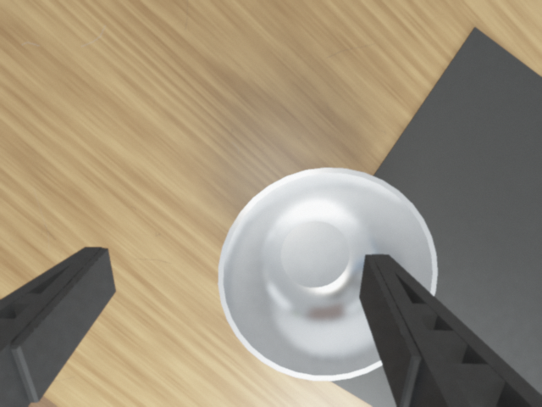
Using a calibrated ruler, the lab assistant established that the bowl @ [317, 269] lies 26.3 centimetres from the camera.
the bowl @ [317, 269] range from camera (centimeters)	26.3
